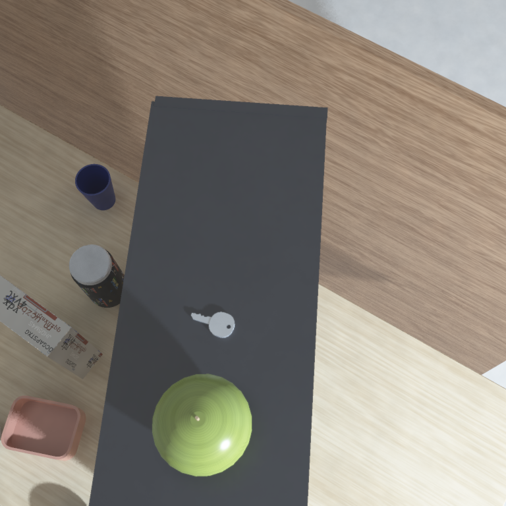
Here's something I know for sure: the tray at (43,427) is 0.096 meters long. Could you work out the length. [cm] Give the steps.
True size = 9.6 cm (given)
There's nothing to calculate: the length is 9.6 cm.
